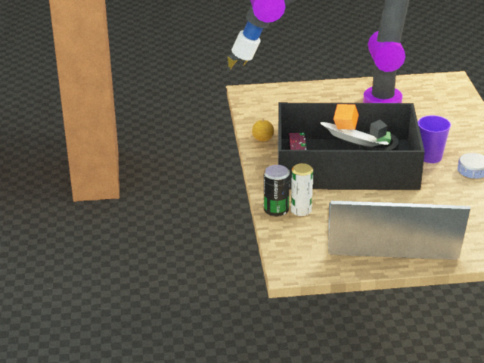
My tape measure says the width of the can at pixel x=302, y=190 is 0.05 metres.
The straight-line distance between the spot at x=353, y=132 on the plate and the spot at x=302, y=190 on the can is 0.35 metres.
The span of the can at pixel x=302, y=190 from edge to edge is 0.05 metres.
